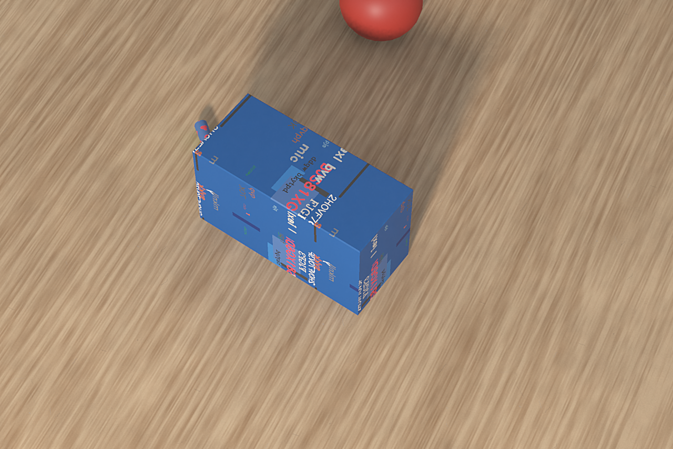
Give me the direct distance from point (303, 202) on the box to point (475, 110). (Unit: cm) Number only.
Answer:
22.3
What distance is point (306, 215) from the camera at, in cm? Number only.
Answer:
115.4
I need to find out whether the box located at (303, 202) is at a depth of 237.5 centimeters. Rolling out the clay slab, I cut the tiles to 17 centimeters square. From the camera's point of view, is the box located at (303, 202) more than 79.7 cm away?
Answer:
Yes.
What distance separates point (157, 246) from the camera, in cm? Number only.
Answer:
124.4
